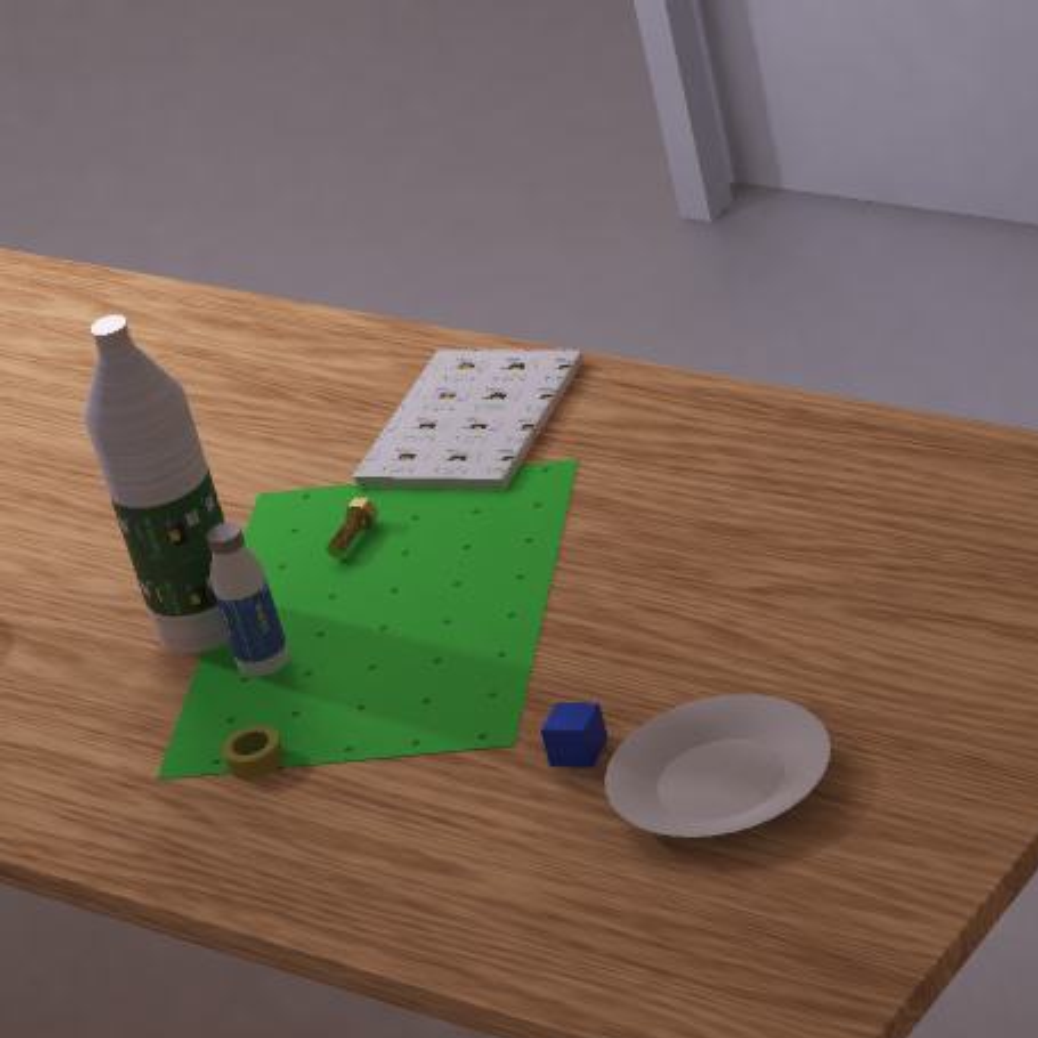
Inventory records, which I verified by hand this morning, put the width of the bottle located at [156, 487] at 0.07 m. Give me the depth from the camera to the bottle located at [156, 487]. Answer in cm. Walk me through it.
True span = 7.0 cm (from the question)
Edges: (110, 499), (206, 467)
Span in the image = √((206 − 110)² + (499 − 467)²) = 101 px
Focal length ≈ 3490 px
Depth = focal length × true span ÷ span in the image = 3490 × 7.0 ÷ 101 = 241.9 cm
